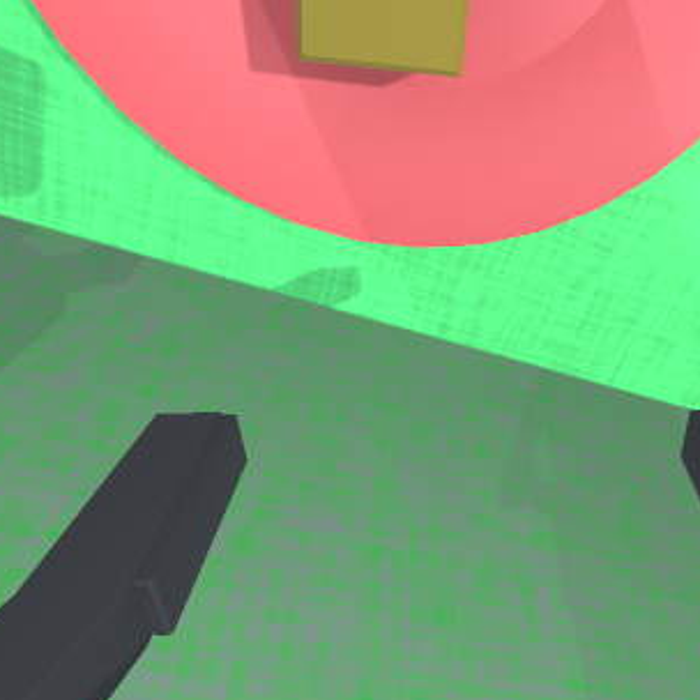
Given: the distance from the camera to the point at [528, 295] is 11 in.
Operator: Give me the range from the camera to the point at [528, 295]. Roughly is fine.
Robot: 11 in
